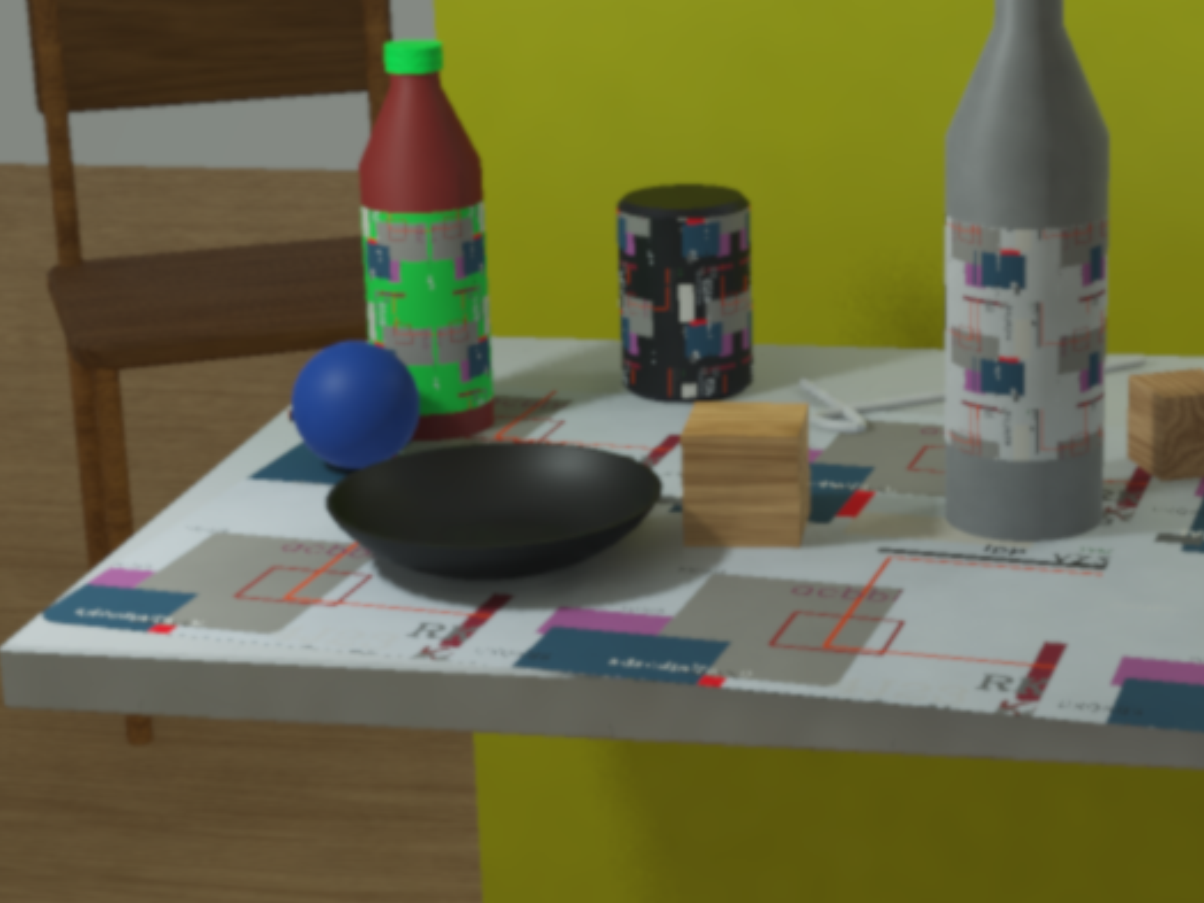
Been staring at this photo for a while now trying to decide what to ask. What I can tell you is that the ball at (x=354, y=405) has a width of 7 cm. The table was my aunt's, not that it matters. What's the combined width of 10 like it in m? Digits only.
0.7

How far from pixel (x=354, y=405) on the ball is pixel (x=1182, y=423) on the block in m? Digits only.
0.46

